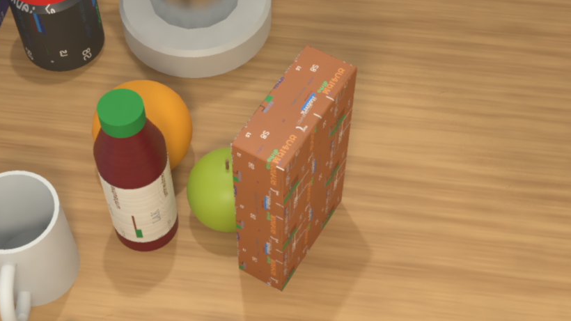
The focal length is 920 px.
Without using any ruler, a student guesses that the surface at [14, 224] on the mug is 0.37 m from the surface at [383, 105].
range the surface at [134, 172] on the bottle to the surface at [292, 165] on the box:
0.12 m
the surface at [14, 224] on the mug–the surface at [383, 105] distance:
0.31 m
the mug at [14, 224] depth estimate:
0.68 m
